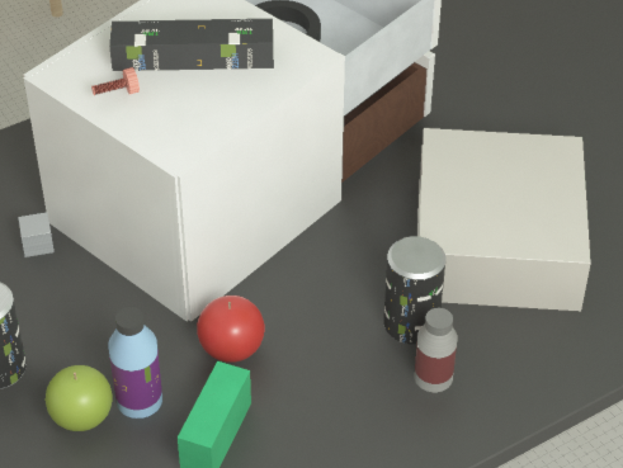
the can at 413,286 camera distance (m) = 1.72
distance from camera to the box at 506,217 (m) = 1.82
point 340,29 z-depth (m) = 2
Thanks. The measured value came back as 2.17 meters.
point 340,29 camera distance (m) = 2.17
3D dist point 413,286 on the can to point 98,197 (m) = 0.42
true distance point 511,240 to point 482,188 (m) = 0.1
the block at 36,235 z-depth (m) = 2.03
